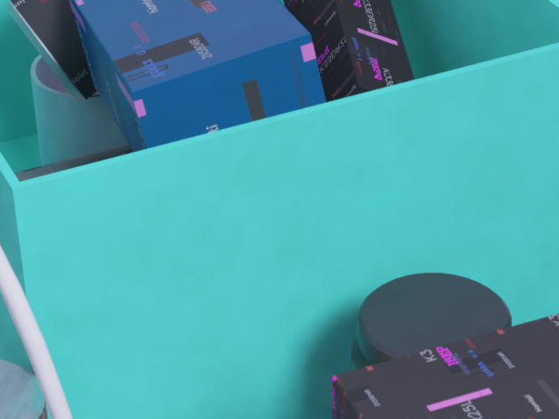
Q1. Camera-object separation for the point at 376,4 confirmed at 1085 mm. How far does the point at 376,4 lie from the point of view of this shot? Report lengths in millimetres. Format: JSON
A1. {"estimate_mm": 1085}

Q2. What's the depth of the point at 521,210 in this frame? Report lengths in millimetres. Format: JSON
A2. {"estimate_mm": 986}

